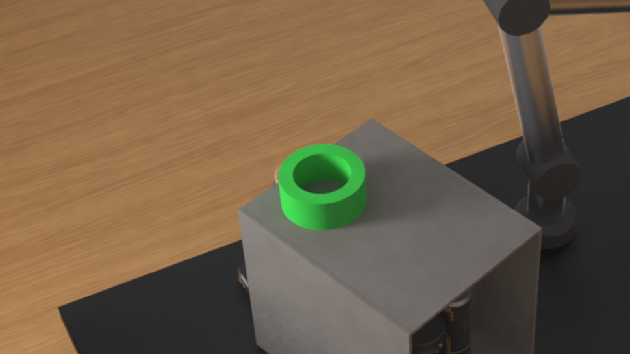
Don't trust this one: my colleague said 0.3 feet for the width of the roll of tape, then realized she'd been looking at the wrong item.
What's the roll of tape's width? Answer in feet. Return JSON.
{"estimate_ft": 0.4}
